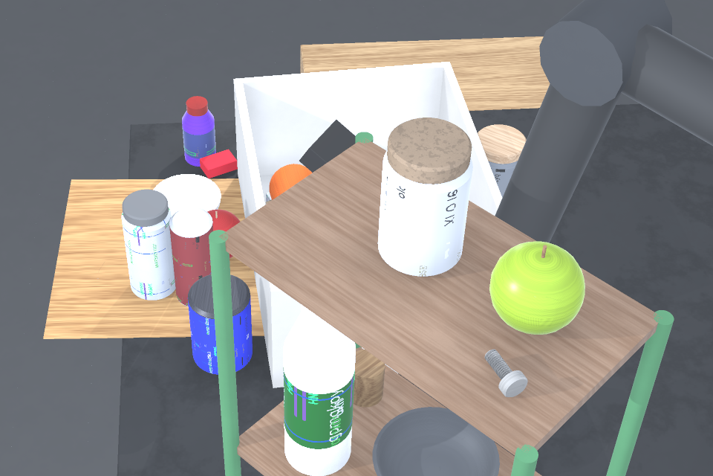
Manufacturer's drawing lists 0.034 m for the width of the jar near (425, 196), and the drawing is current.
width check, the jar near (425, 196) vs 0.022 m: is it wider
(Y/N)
Y

